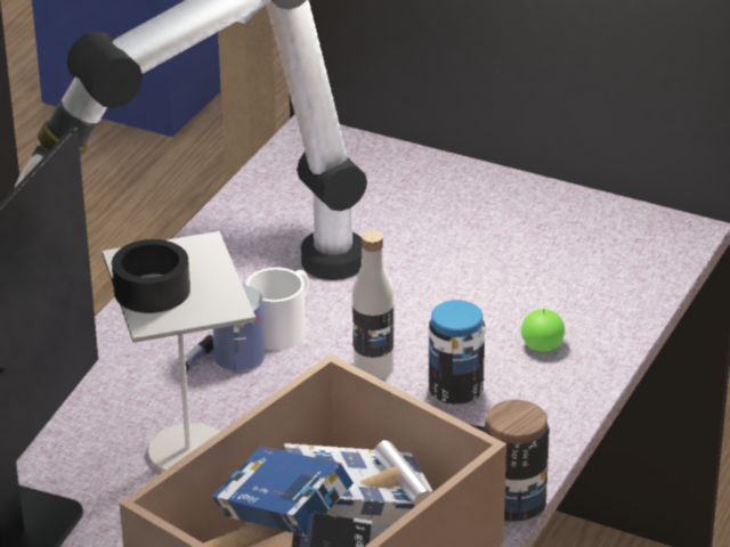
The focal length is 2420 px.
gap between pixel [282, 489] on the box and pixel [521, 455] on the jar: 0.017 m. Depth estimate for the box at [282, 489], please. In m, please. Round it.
3 m
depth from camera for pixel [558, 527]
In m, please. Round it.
4.3 m
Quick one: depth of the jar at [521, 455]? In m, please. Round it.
3.2 m
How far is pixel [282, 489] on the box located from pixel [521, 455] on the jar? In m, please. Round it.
It looks closer to 0.4 m, so I'd double-check that 0.017 m.
